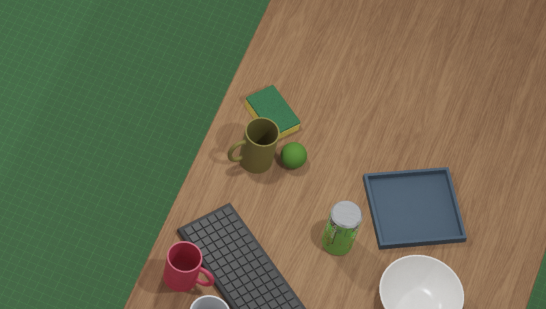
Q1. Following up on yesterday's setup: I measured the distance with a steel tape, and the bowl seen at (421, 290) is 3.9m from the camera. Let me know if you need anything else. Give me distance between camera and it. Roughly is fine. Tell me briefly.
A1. The depth is 3.9m.

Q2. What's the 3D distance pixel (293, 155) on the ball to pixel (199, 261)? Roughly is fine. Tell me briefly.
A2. 0.3m

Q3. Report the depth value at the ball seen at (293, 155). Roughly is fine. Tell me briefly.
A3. The depth is 4m.

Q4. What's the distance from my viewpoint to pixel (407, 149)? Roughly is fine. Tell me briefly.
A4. The camera is 4.1m from pixel (407, 149).

